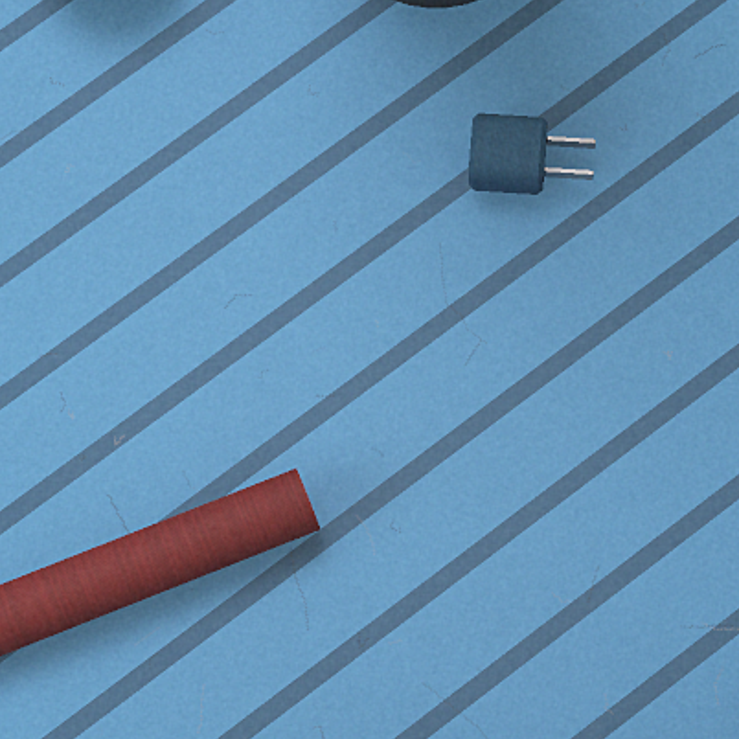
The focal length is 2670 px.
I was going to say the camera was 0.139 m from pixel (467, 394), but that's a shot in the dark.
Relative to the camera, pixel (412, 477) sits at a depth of 1 m.
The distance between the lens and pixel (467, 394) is 1.007 m.
